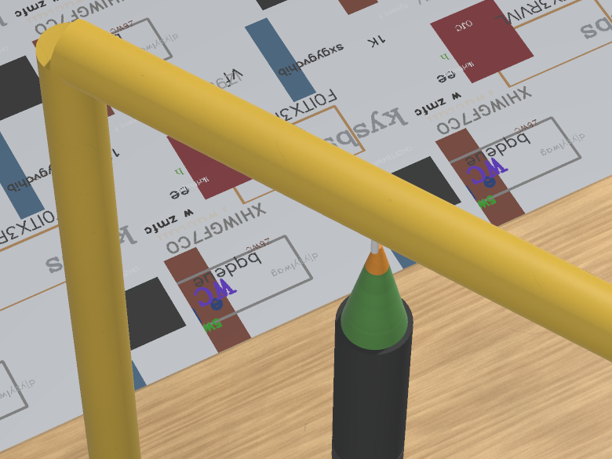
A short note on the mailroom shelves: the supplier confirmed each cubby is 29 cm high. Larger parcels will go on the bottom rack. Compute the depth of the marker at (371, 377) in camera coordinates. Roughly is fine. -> The camera is separated from the marker at (371, 377) by 54 cm.
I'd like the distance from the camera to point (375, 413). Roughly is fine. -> Point (375, 413) has a depth from the camera of 56 cm.
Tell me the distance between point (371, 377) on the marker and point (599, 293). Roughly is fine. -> The Euclidean distance from point (371, 377) on the marker to point (599, 293) measures 7 cm.
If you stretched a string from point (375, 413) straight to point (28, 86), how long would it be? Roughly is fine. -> Measured point to point, point (375, 413) and point (28, 86) are 158 cm apart.
